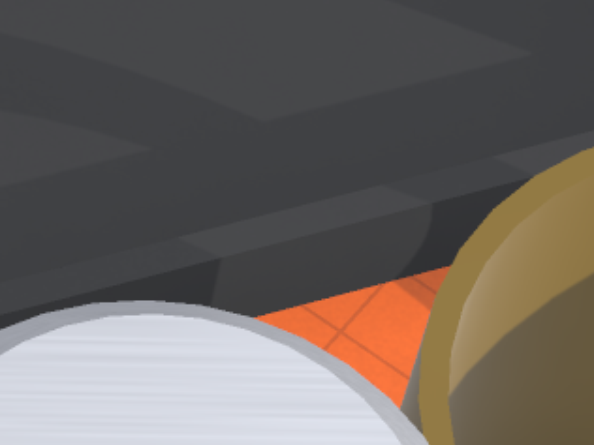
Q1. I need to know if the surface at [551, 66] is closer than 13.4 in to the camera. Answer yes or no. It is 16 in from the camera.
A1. No

